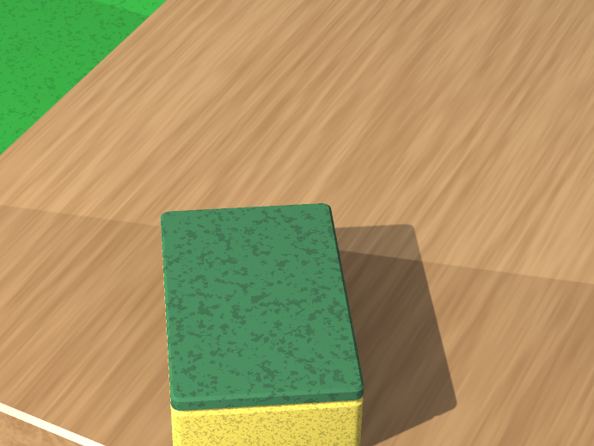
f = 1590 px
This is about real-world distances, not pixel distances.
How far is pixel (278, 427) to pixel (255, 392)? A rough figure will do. 2 cm.
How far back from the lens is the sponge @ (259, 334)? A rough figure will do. 55 cm.
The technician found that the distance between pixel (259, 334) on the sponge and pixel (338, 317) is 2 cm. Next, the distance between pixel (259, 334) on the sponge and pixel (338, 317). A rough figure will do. 2 cm.
